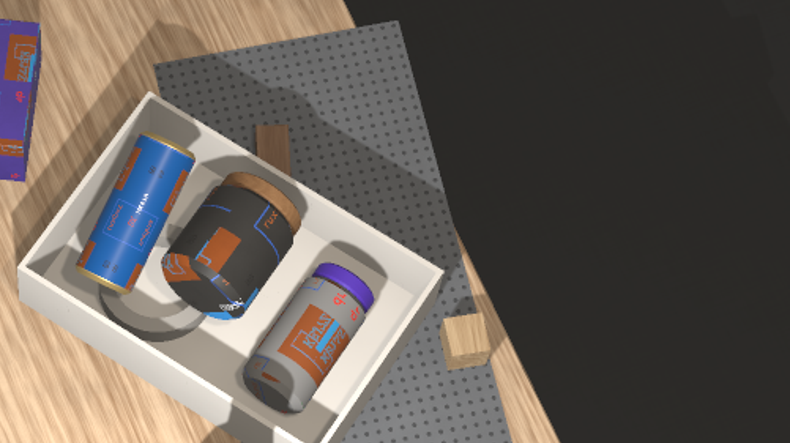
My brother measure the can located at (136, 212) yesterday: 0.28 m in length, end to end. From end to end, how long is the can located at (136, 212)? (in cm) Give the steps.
Actual size = 28.0 cm (given)
So the length is 28.0 cm.
